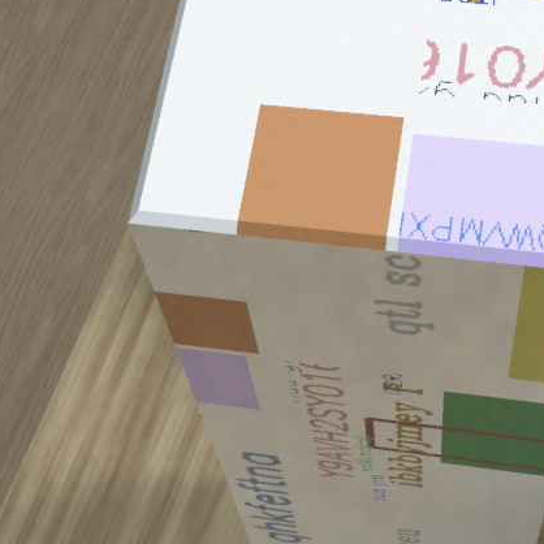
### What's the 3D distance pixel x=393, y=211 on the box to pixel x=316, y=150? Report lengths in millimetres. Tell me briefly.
~8 mm

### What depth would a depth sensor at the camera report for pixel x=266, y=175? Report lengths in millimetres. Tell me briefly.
111 mm, roughly.

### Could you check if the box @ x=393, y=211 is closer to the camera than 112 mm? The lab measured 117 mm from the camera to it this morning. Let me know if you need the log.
no

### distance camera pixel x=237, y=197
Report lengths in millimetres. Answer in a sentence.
The depth is 119 mm.

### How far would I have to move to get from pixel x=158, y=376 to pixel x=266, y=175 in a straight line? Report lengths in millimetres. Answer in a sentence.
I get 229 mm.

